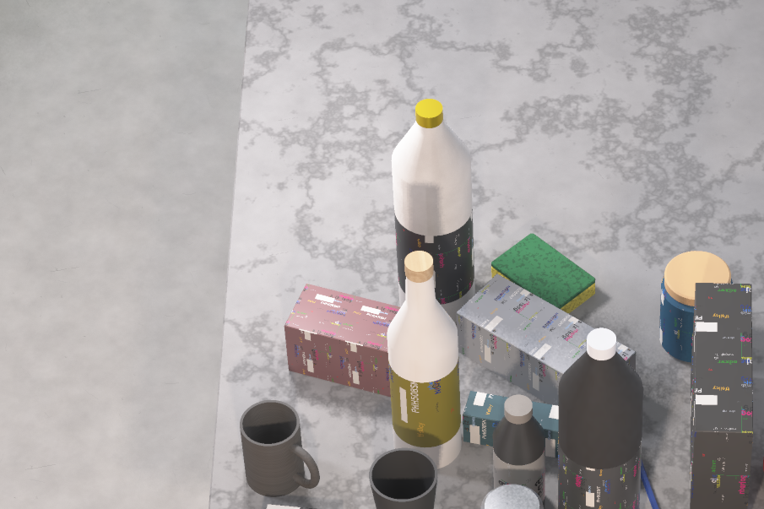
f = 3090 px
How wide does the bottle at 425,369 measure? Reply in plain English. Looks like 0.07 m.
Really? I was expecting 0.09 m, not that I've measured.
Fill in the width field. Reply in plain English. Close to 0.07 m.
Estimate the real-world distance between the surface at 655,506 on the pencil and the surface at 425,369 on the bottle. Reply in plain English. About 0.3 m.
